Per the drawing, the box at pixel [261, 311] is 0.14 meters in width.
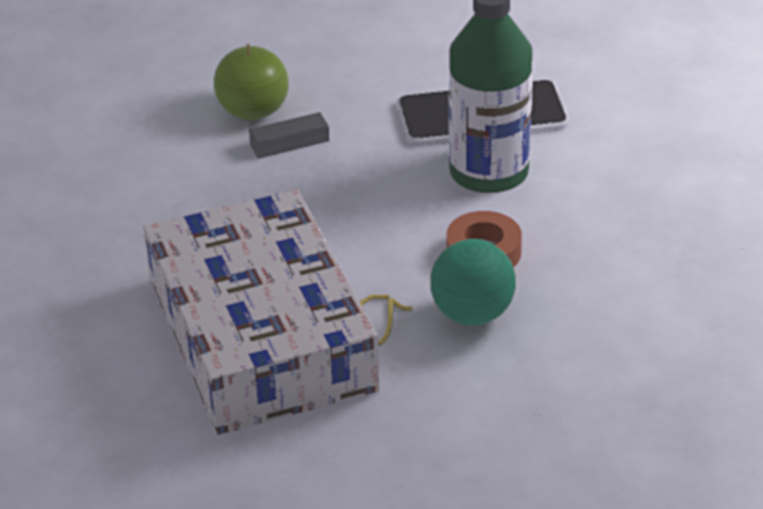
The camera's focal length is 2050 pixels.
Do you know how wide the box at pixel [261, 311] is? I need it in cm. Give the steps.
Real size = 14.0 cm, as given
There's nothing to calculate: the width is 14.0 cm.
